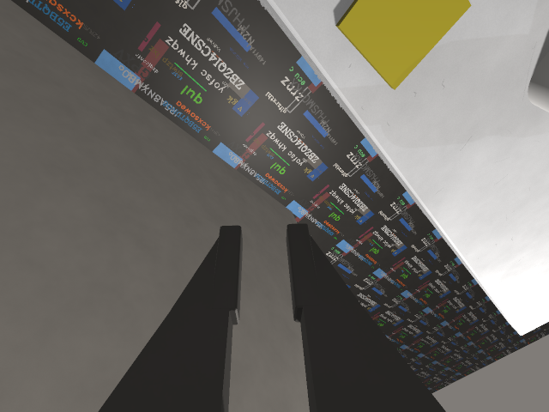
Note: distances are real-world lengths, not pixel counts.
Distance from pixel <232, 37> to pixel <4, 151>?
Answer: 619 millimetres.
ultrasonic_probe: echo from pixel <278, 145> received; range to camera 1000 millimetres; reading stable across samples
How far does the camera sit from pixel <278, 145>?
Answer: 1000 millimetres.
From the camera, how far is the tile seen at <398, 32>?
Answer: 152 millimetres.
